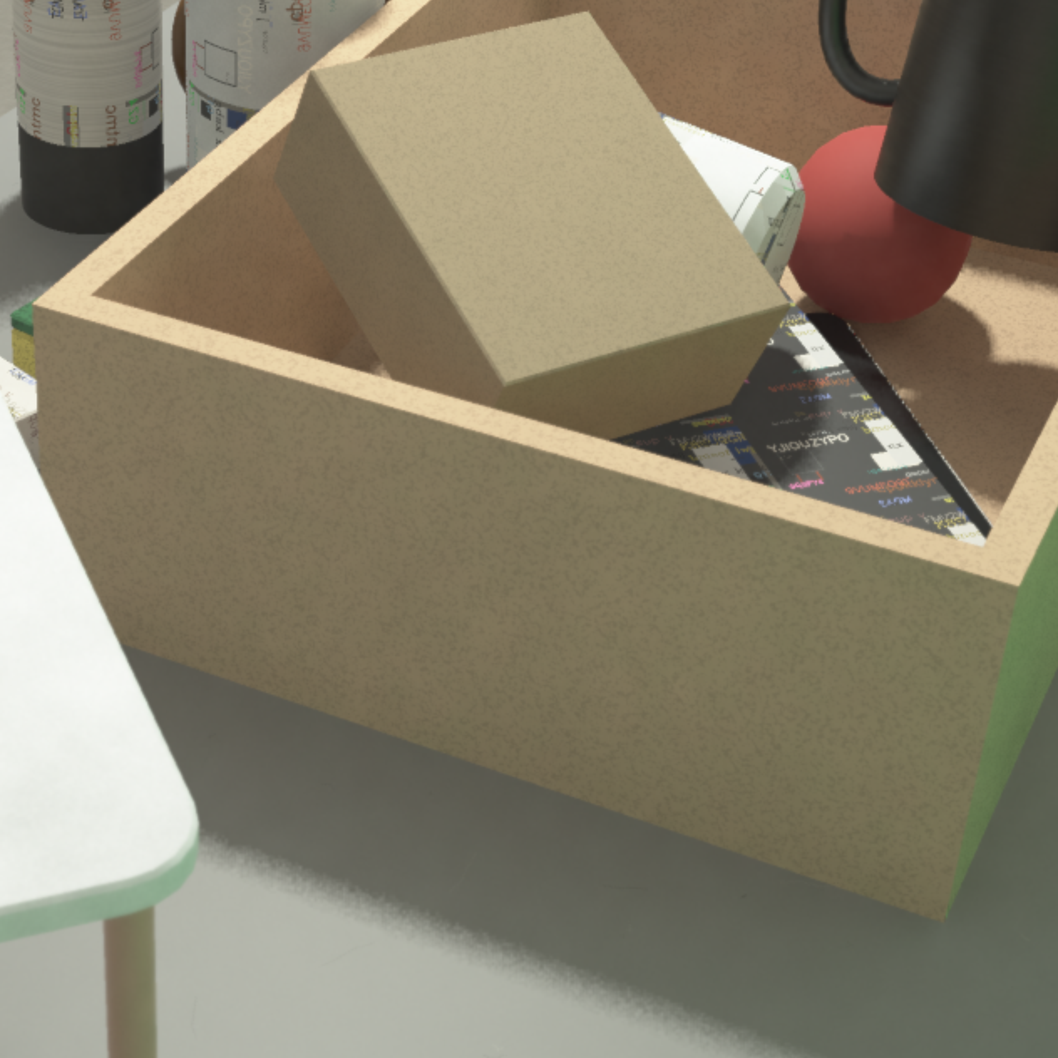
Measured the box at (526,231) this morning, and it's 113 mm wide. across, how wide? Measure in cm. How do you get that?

True size ≈ 11.3 cm, as given
No estimate is needed, so the answer is 11.3 cm.
